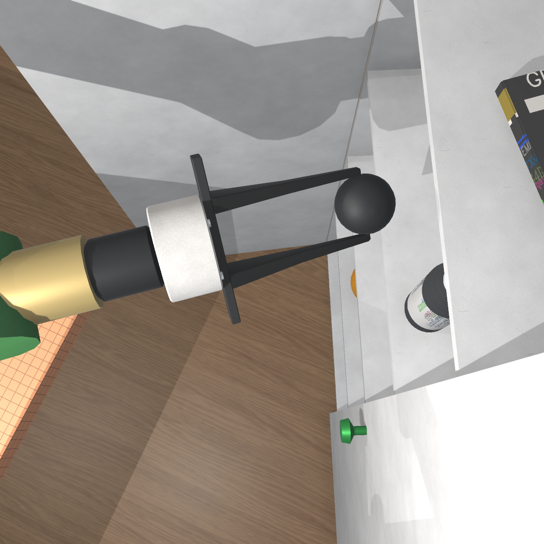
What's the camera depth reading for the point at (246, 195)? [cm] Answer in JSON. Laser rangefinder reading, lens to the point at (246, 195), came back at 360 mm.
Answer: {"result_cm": 36}
